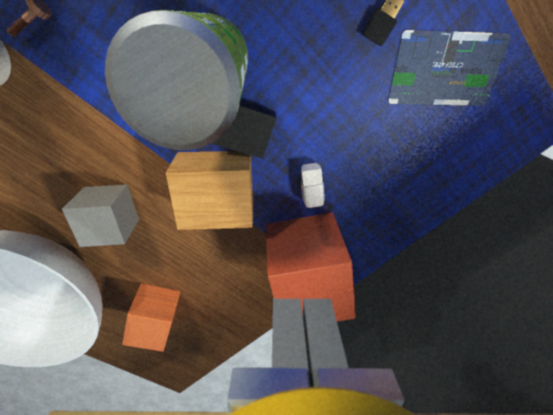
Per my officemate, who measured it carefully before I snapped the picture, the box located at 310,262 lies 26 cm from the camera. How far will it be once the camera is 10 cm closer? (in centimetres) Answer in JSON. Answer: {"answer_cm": 16}
